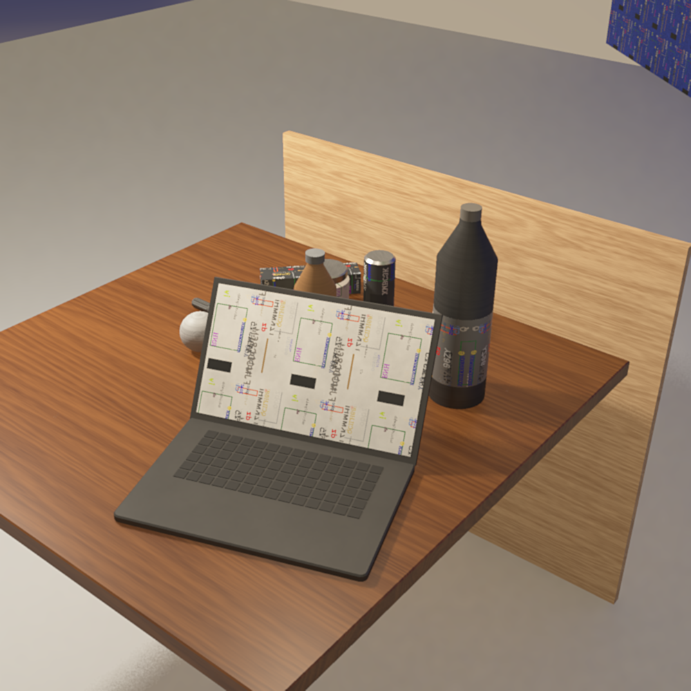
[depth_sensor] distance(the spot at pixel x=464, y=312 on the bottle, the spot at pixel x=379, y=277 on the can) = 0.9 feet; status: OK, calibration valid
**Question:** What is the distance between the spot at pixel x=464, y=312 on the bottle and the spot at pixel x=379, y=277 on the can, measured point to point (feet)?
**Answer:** 0.9 feet

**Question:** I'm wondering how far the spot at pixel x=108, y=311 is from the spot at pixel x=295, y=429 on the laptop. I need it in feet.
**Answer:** 1.8 feet

